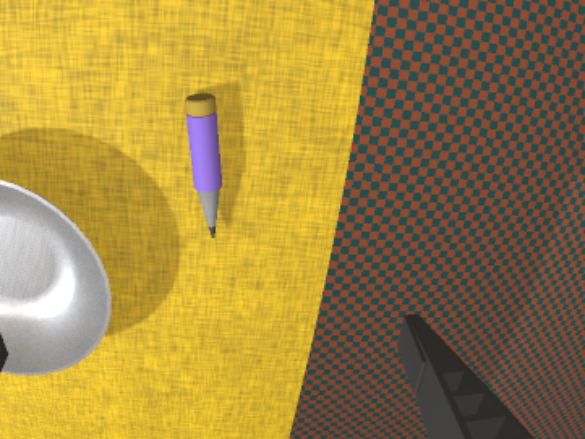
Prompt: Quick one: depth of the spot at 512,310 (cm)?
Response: I'd say 169.5 centimeters.

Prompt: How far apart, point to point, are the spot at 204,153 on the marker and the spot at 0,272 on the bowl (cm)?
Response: 19.2 centimeters or so.

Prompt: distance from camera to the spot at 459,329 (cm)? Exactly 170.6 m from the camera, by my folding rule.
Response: That 170.6 m doesn't fit this picture. I'd estimate 170.6 centimeters.

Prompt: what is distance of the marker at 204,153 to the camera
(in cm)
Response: It's 32.4 centimeters away.

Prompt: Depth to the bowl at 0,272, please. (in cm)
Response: It's roughly 36.6 centimeters from the lens.

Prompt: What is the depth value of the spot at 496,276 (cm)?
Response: About 161.2 centimeters.

